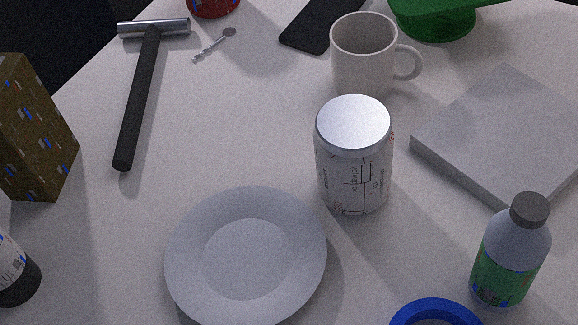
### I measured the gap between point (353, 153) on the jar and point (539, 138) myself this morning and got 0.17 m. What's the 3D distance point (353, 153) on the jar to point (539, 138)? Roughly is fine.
The segment joining point (353, 153) on the jar and point (539, 138) has a length of 0.17 m.

